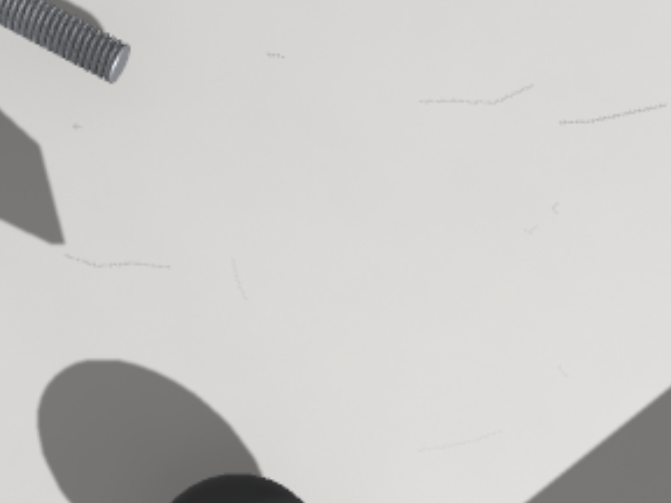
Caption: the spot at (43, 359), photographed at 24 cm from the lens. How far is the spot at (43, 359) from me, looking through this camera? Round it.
The camera is 24 cm from the spot at (43, 359).
